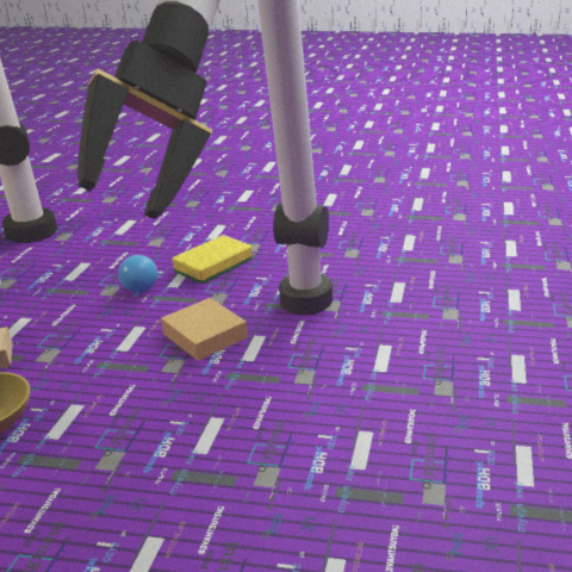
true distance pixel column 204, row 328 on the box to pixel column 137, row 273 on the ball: 7 in
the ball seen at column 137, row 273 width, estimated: 2.1 in
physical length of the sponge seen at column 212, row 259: 4.7 in
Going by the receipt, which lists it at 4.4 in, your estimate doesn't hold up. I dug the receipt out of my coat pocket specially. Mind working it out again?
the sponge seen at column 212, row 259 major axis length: 4.4 in
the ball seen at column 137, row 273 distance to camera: 38.3 in
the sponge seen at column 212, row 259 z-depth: 41 in
